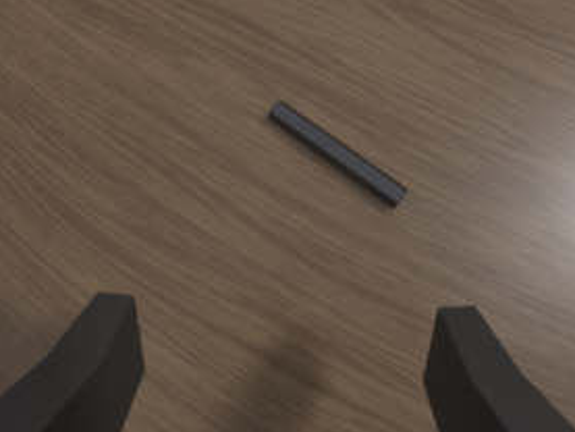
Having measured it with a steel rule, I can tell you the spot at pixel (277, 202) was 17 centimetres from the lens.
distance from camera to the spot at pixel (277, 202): 17 centimetres
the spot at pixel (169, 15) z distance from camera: 19 centimetres
